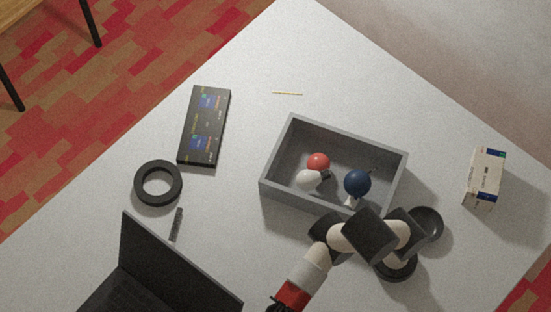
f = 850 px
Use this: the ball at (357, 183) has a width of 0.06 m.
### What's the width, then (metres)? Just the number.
0.06

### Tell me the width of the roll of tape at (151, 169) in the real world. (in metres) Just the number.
0.11

